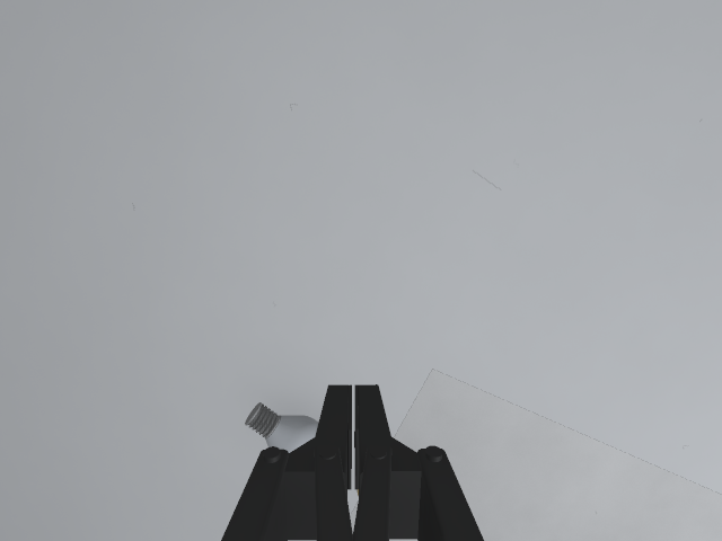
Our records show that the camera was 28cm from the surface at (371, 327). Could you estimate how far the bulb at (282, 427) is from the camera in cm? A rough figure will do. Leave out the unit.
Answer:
26
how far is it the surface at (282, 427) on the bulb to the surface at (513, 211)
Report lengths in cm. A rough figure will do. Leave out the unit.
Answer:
23
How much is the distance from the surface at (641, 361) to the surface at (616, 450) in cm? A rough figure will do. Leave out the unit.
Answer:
8
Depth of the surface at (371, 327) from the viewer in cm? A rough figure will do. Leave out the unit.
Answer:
28
